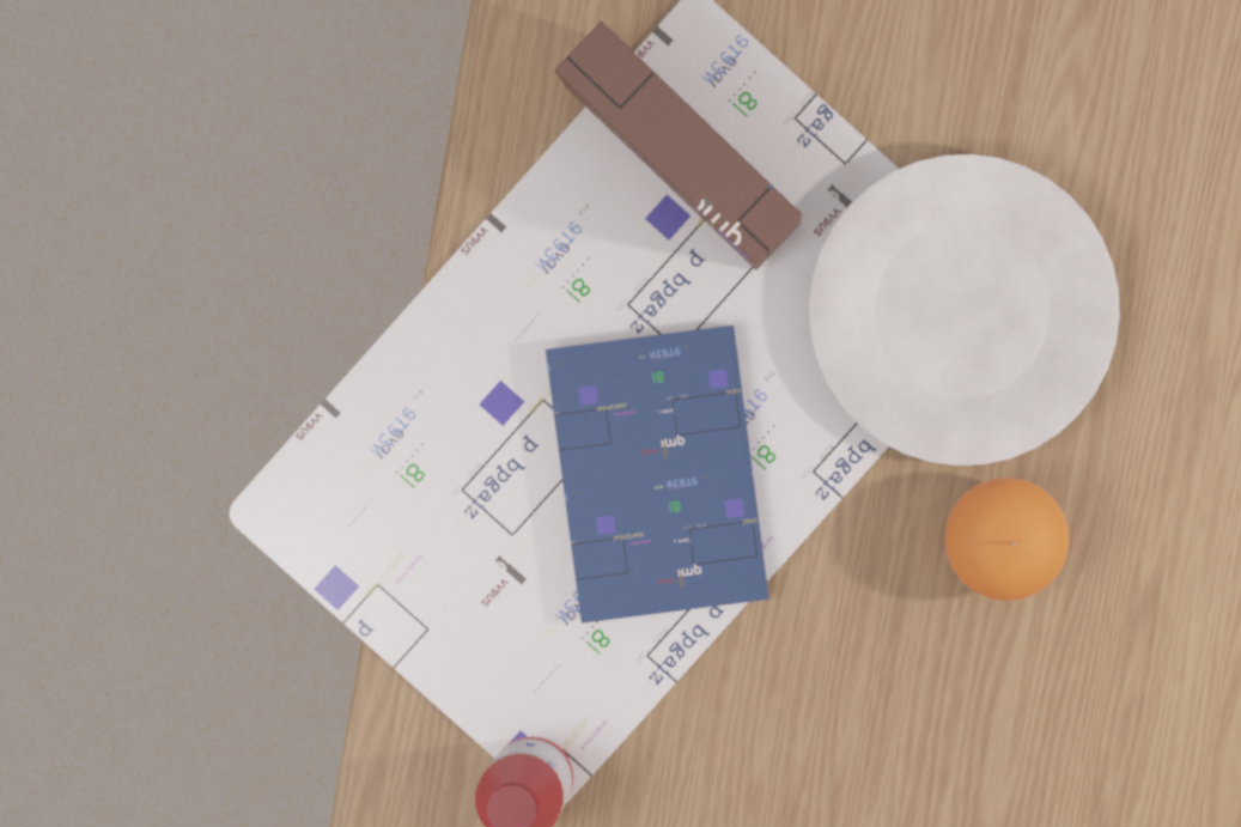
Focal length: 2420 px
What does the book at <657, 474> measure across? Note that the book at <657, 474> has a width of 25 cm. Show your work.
Physical size = 25.0 cm (from the question)
There's nothing to calculate: the width is 25.0 cm.
